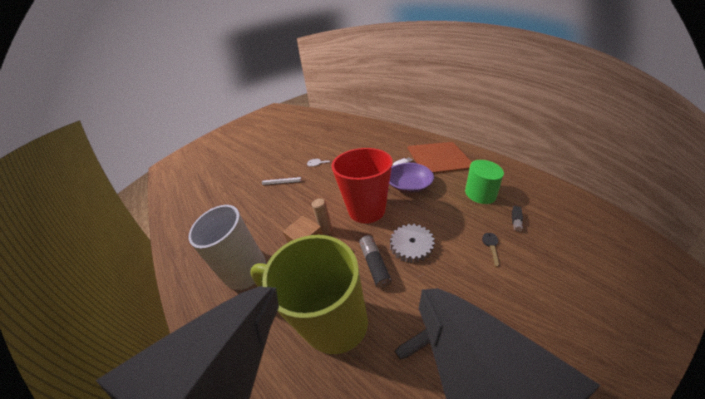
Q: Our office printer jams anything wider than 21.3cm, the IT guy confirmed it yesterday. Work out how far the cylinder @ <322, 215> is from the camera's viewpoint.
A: 29.1cm
